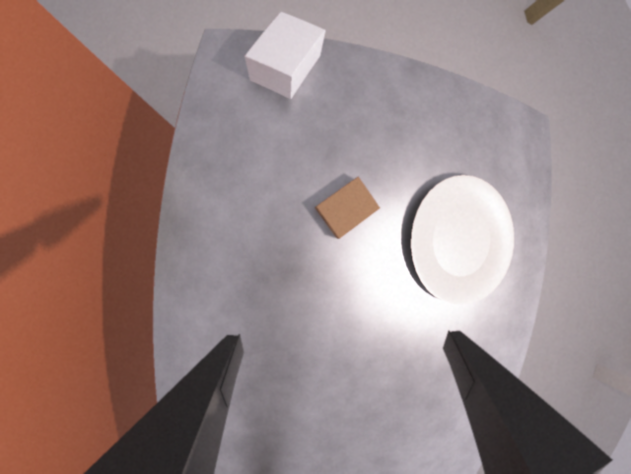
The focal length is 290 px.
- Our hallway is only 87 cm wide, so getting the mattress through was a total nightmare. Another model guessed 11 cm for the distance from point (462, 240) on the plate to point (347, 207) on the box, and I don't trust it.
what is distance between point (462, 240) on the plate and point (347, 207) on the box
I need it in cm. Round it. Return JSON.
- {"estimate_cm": 18}
